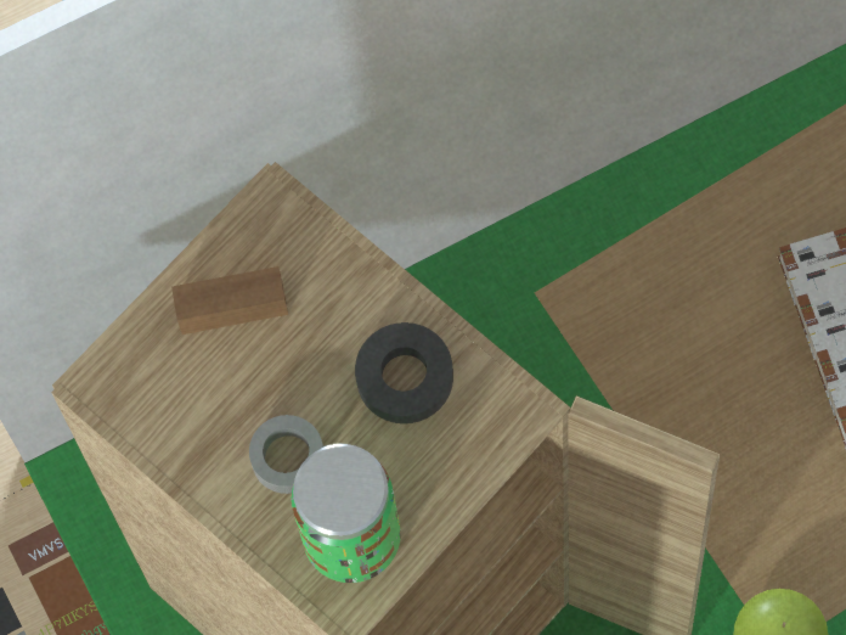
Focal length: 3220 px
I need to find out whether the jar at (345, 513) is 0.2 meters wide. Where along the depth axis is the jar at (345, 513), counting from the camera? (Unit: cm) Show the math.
Physical size ≈ 6.6 cm
Endpoints: (298, 528), (394, 498)
Apparent size = sqrt((394 - 298)^2 + (528 - 498)^2) = 101 px
Depth = focal length * physical size / apparent size = 3220 * 6.6 / 101 = 210.4 cm
